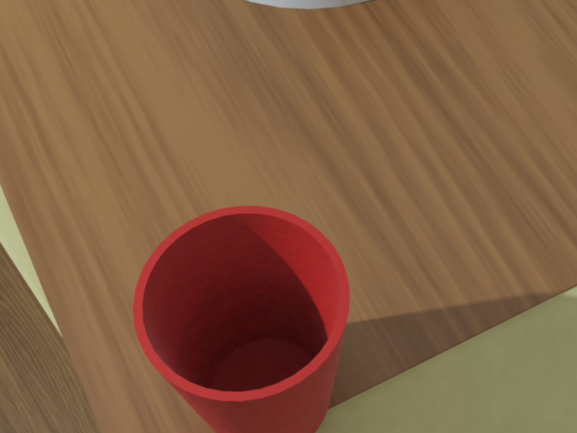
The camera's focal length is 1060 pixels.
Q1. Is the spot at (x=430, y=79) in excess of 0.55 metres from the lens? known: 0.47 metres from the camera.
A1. No

